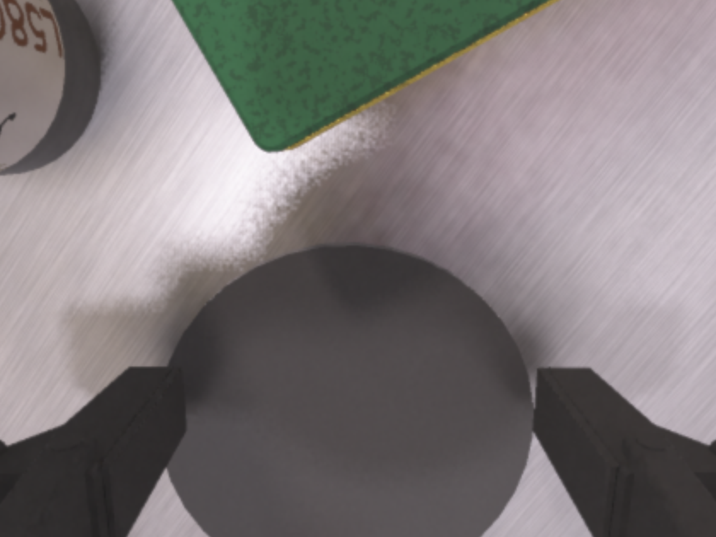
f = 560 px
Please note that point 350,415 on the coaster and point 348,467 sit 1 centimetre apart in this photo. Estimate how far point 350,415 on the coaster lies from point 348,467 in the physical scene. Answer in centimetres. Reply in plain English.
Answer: 1 centimeter
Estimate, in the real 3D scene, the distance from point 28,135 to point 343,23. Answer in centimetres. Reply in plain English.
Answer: It comes to 4.4 centimeters.
